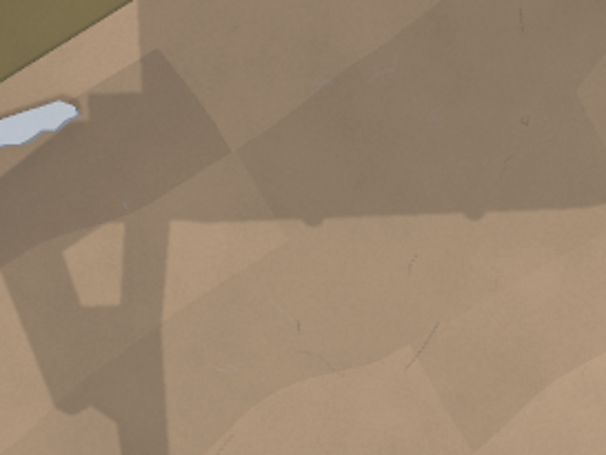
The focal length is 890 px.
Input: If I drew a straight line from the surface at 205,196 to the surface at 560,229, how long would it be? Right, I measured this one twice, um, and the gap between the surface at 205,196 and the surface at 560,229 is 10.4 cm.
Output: 10.4 cm
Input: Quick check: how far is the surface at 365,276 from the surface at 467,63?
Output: 6.9 cm
